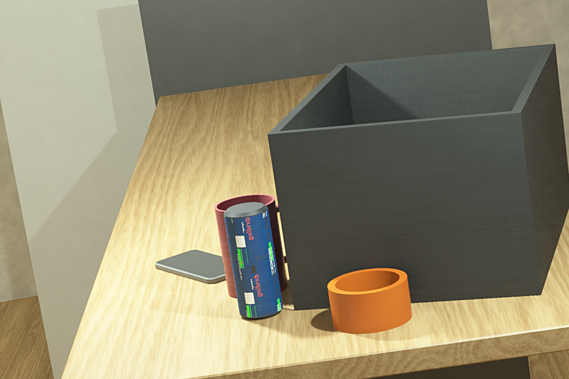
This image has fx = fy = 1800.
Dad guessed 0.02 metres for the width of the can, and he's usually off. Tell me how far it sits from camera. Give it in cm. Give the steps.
Physical size ~ 5.2 cm
Edge pixels: (232, 264), (275, 257)
Apparent size = sqrt((275 - 232)**2 + (264 - 257)**2) = 44 px
Depth = focal length * physical size / apparent size = 1800 * 5.2 / 44 = 212.7 cm
